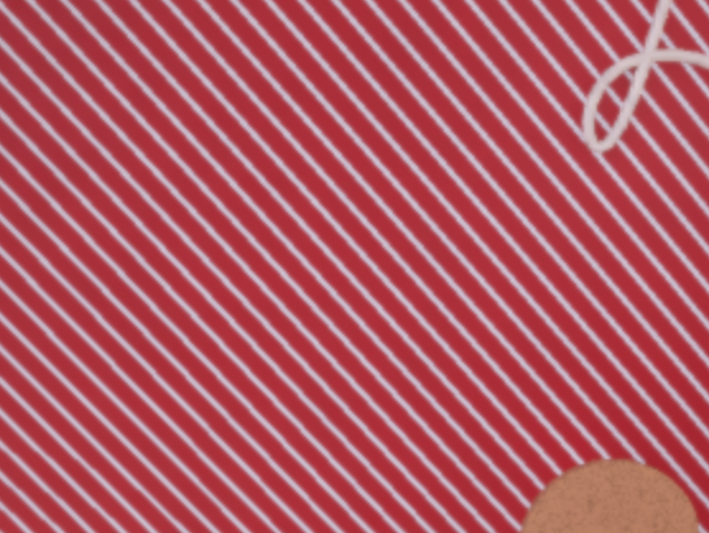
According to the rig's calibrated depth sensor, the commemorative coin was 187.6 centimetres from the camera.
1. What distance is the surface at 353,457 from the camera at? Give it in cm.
roughly 43.4 cm
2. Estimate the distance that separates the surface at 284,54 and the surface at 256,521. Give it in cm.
roughly 21.4 cm
